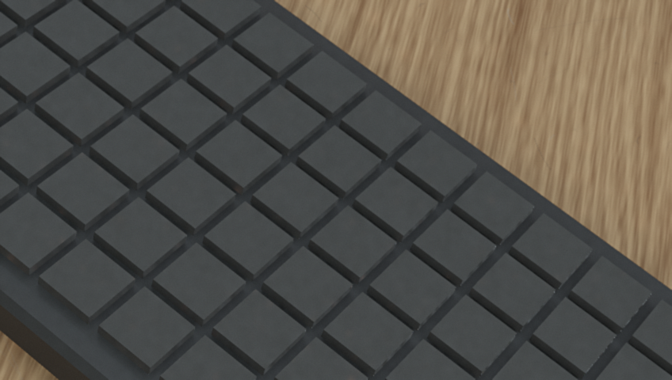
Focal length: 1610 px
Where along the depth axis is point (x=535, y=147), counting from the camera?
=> 464mm.
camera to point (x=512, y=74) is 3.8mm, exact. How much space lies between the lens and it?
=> It looks closer to 480mm, so I'd double-check that 3.8mm.
